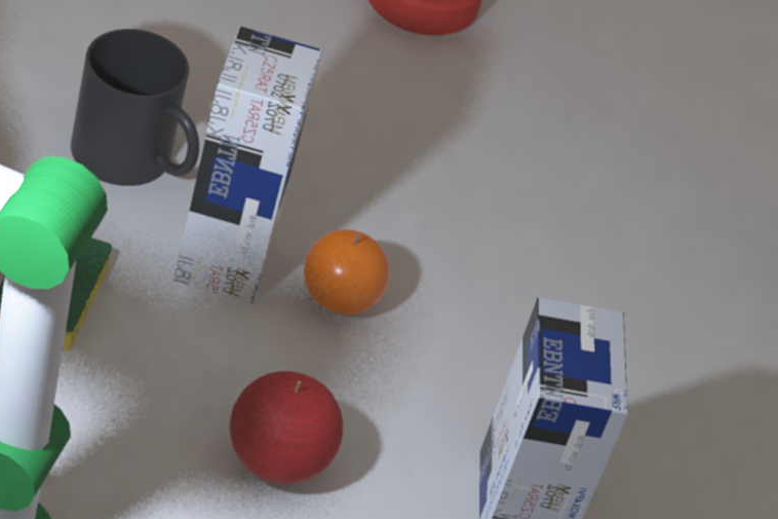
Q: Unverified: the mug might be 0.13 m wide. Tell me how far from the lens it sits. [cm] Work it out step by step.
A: Actual span ≈ 8.5 cm
Opposite edges: (77, 107), (181, 107)
Span in pixels = 181 - 77 = 104 px
Focal length ≈ 2590 px
Depth = focal length · actual span / span in pixels = 2590 · 8.5 / 104 = 211.7 cm
